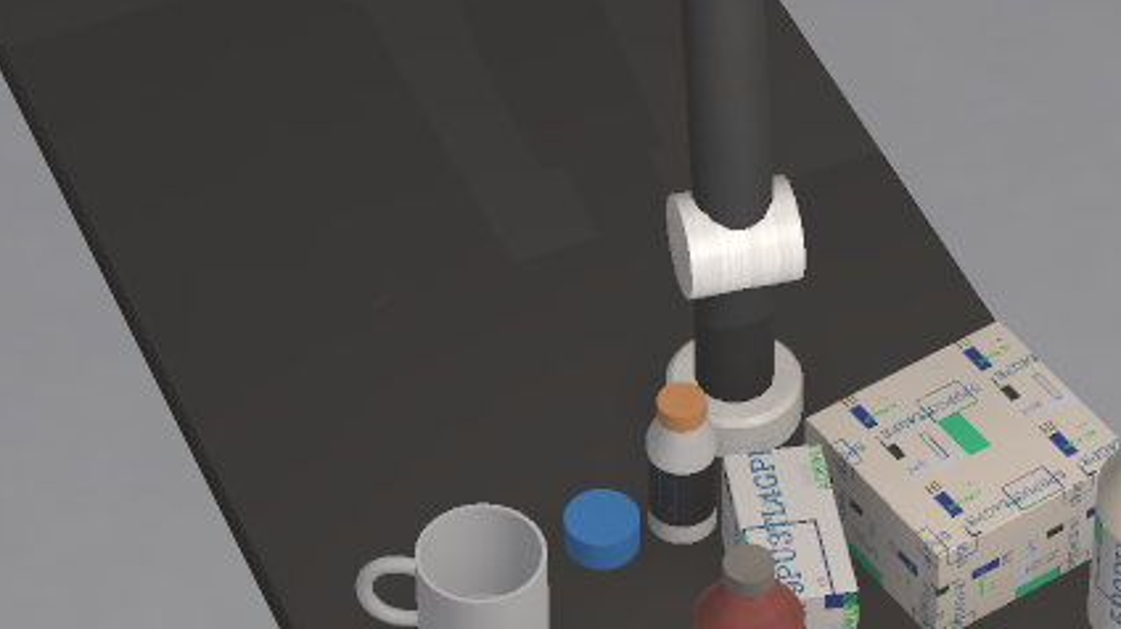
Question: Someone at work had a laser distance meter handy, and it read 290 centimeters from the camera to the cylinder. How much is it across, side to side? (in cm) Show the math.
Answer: Depth = 290.0 cm (as stated)
Opposite edges: (564, 529), (638, 529)
Size in the image = 638 - 564 = 74 px
Focal length ≈ 5180 px
Actual size = depth · size in the image / focal length = 290.0 · 74 / 5180 = 4.1 cm
